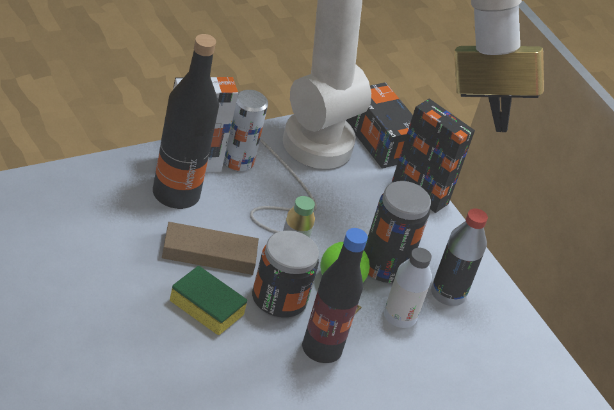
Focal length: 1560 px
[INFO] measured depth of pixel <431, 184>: 251 centimeters
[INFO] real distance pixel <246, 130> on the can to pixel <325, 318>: 40 centimeters
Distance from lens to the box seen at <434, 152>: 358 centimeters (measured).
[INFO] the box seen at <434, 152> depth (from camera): 358 centimeters
